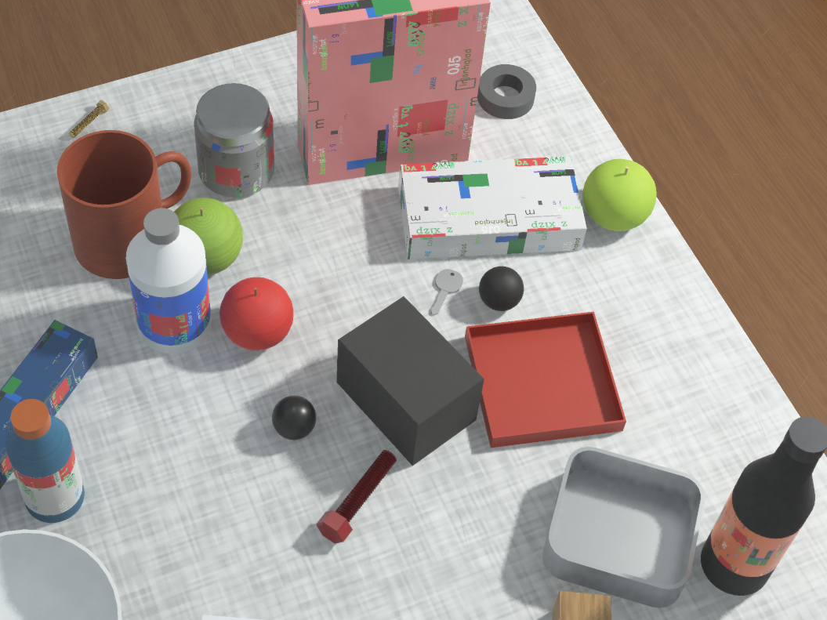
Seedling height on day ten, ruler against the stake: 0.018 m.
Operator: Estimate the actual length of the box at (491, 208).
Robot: roughly 0.18 m
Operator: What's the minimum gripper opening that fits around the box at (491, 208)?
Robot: roughly 0.1 m
